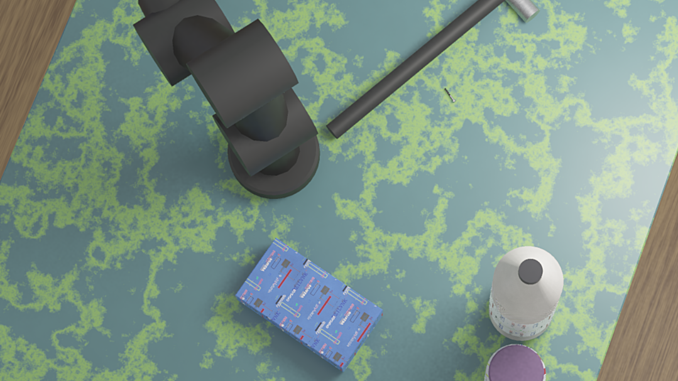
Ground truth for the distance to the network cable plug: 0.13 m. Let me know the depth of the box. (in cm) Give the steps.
Actual size ~ 17.8 cm
Edge pixels: (255, 267), (364, 341)
Size in the image = sqrt((364 - 255)**2 + (341 - 267)**2) = 132 px
Focal length ~ 2250 px
Depth = focal length * actual size / size in the image = 2250 * 17.8 / 132 = 303.4 cm
